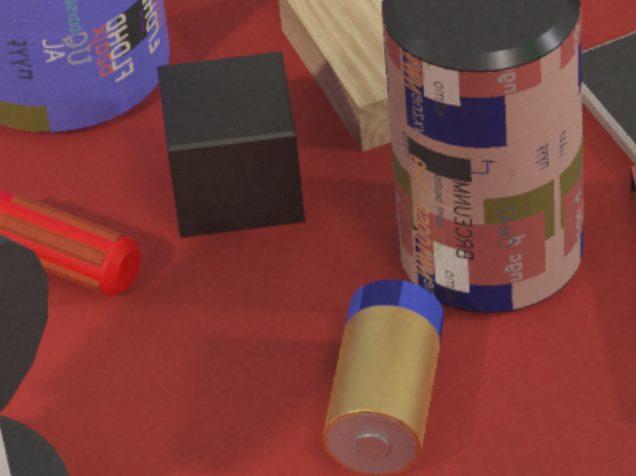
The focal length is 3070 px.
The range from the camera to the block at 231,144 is 1079 millimeters.
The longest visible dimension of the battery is 68 millimeters.
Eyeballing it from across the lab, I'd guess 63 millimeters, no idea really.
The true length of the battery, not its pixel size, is 68 millimeters.
